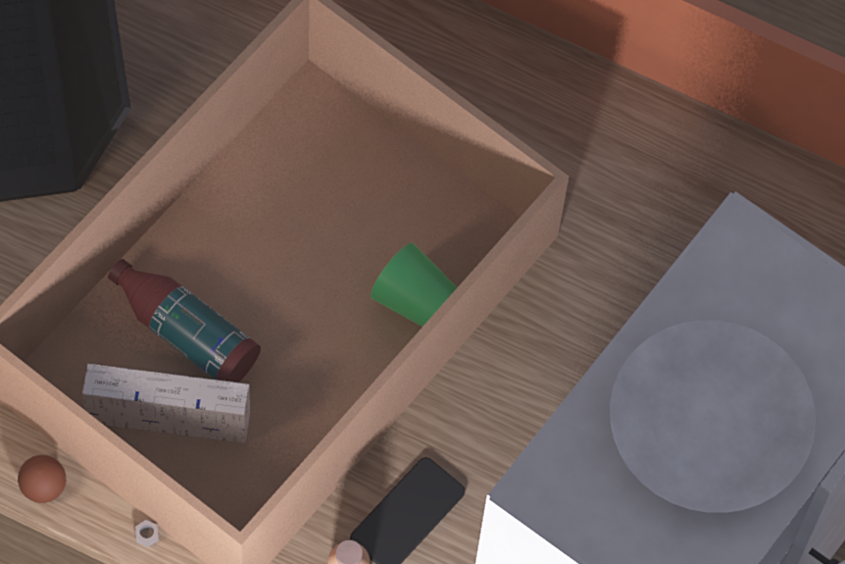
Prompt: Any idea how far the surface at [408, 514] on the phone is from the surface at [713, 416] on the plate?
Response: 0.65 m

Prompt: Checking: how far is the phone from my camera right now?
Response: 3.81 m

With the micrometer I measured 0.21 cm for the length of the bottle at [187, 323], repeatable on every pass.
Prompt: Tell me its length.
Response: It looks closer to 0.21 m, so I'd double-check that 0.21 cm.

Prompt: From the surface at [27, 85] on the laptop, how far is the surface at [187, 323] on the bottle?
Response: 0.4 m

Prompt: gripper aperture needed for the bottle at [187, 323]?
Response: 0.06 m

